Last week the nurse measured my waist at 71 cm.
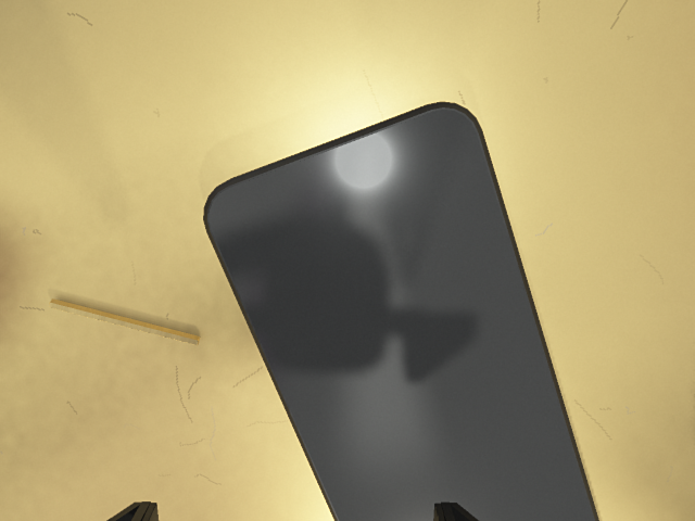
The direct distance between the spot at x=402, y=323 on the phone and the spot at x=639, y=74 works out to 9 cm.
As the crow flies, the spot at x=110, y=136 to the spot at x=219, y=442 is 10 cm.
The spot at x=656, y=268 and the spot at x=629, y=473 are 7 cm apart.
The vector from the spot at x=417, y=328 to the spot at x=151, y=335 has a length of 8 cm.
